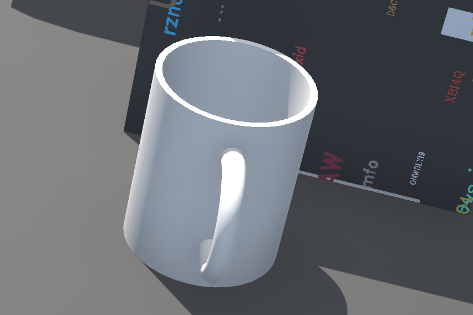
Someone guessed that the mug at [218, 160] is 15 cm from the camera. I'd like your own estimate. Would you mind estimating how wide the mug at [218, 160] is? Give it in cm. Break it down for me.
Depth ≈ 77.6 cm
Edges: (139, 146), (296, 177)
Size in the image = √((296 - 139)² + (177 - 146)²) = 160 px
Focal length ≈ 1810 px
Physical size = depth · size in the image / focal length = 77.6 · 160 / 1810 = 6.9 cm
